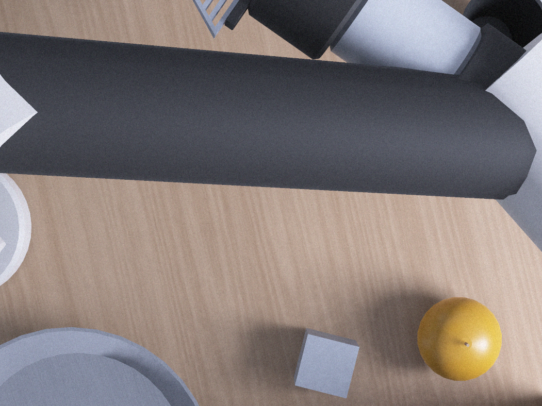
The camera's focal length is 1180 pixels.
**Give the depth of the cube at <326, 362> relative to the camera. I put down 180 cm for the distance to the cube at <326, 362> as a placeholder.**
97.6 cm.

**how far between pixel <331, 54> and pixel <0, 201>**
About 30.6 cm.

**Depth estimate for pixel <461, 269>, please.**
101.9 cm.

